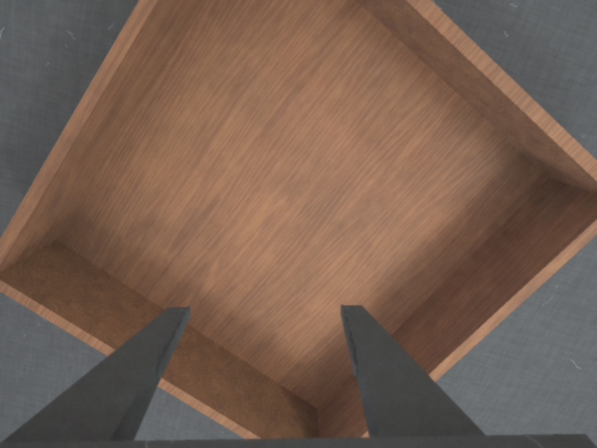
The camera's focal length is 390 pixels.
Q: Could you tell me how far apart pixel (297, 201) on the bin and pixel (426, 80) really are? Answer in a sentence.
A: The distance is about 127 millimeters.
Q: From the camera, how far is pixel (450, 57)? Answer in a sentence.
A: It's roughly 227 millimeters from the lens.
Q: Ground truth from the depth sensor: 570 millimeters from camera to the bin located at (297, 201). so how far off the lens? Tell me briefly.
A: Based on your figure, 570 millimeters.
